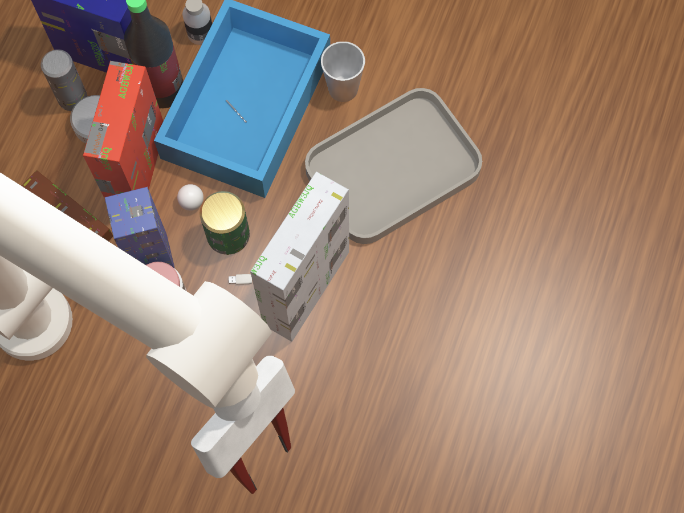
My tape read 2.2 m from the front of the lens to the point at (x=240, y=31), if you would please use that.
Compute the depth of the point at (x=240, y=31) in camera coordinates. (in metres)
2.2

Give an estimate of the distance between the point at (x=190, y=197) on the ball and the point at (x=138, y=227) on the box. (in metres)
0.21

